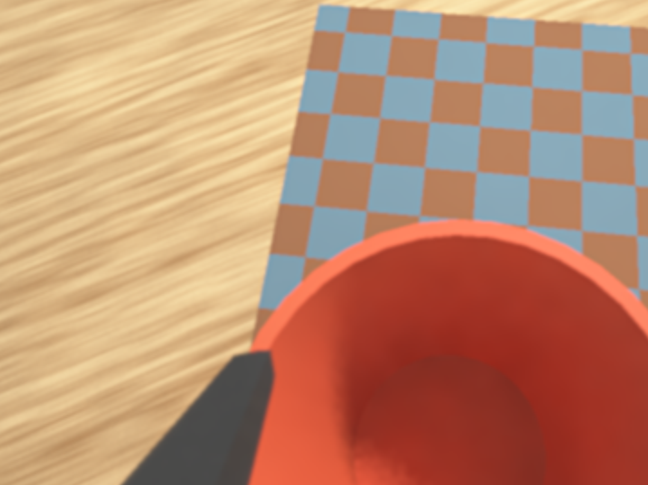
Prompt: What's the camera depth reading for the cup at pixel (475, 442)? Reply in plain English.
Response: The z-distance from the camera to the cup at pixel (475, 442) is 6.8 inches.

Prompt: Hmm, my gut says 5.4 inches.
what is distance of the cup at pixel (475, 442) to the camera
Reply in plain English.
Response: The distance from the camera to the cup at pixel (475, 442) is 6.8 inches.

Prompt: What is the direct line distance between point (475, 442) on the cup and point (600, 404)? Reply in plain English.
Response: From point (475, 442) on the cup to point (600, 404) it is 1.9 inches.

